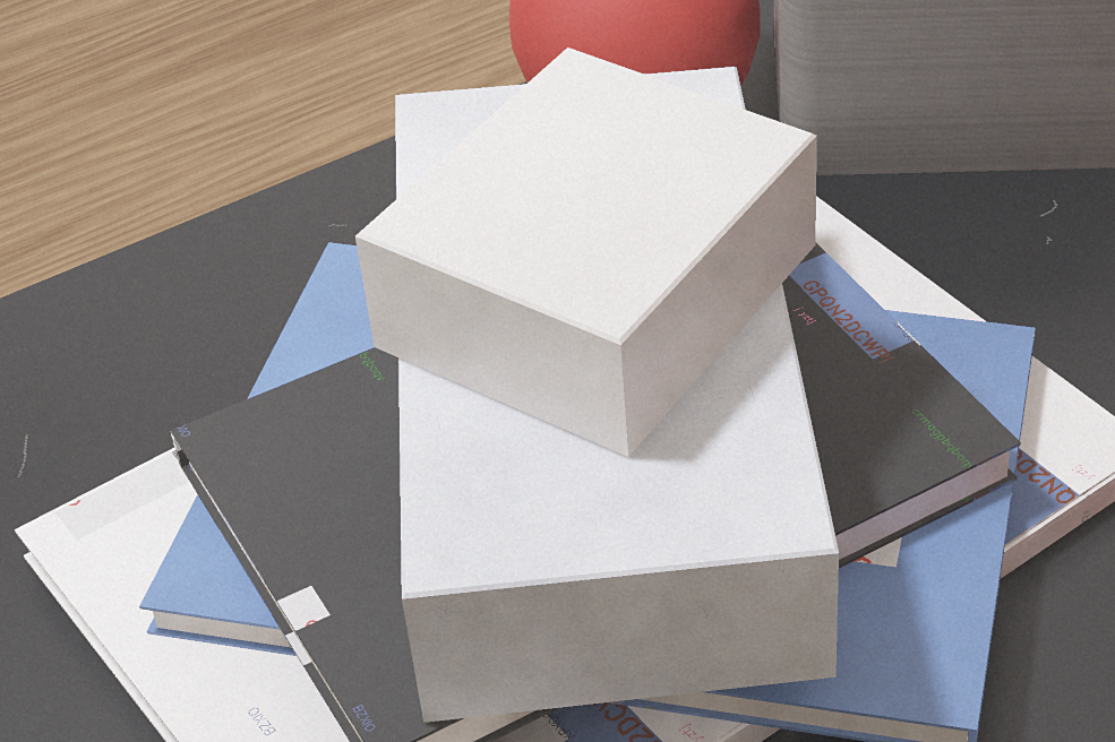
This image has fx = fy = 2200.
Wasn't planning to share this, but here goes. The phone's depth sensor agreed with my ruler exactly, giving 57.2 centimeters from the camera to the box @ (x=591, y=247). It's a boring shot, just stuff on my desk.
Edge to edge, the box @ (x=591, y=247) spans 9.7 centimeters.
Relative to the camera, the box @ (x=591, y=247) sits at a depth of 57.2 centimeters.
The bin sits 76.6 centimeters from the camera.
